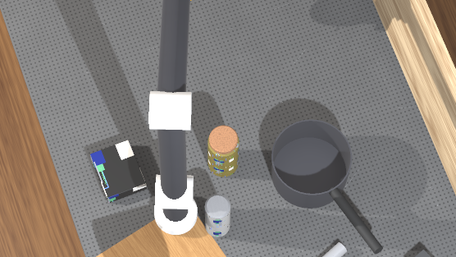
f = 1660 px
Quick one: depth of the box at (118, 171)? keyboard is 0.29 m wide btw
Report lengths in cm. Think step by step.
Real size ~ 8.6 cm
Edges: (99, 178), (137, 164)
Size in the image = sqrt((137 - 99)**2 + (178 - 164)**2) = 40 px
Distance from the camera = focal length * real size / size in the image = 1660 * 8.6 / 40 = 356.9 cm
